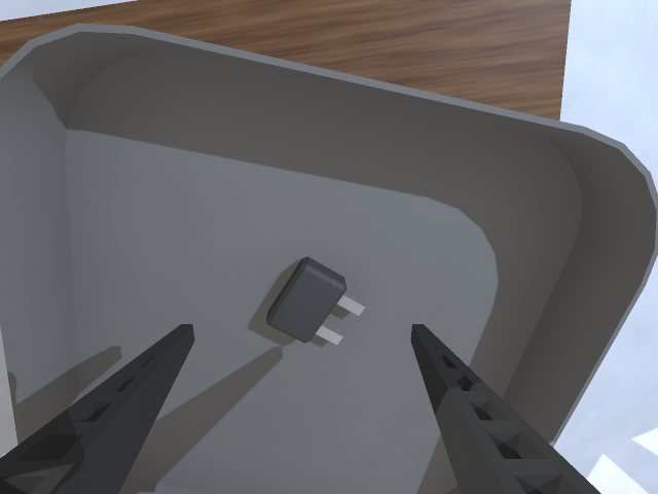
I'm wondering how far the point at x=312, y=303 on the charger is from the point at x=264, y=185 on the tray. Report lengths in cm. 6.4 cm
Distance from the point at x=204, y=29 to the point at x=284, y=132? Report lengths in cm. 5.4 cm
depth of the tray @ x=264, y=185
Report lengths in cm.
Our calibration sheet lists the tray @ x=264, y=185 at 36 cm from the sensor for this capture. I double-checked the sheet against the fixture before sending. 36 cm
